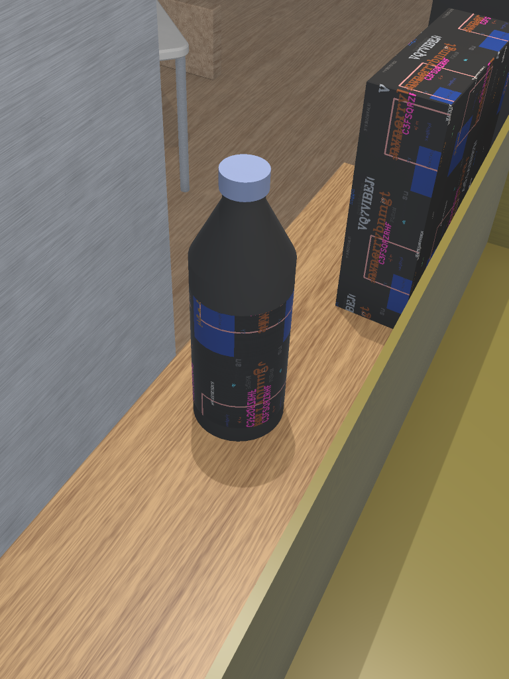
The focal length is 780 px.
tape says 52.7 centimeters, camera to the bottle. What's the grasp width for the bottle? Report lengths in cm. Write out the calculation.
Distance = 52.7 cm (as stated)
Edge pixels: (189, 299), (293, 296)
Apparent size = sqrt((293 - 189)^2 + (299 - 296)^2) = 104 px
Physical size = distance * apparent size / focal length = 52.7 * 104 / 780 = 7.0 cm
